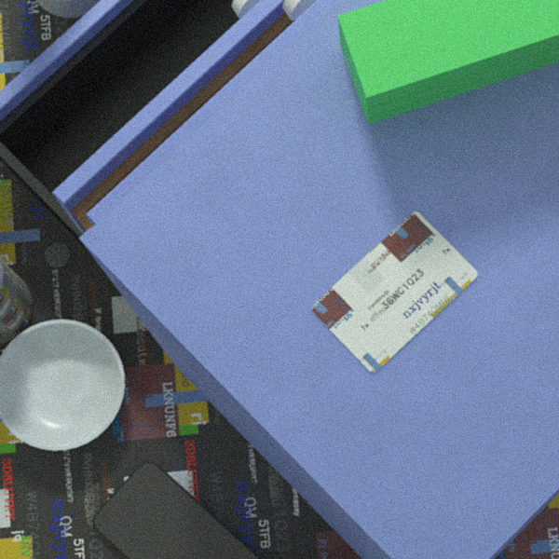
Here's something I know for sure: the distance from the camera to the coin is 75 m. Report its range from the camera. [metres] Roughly 1.512 m. The 75 m figure must have the wrong number or unit.
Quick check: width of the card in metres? Around 0.053 m.
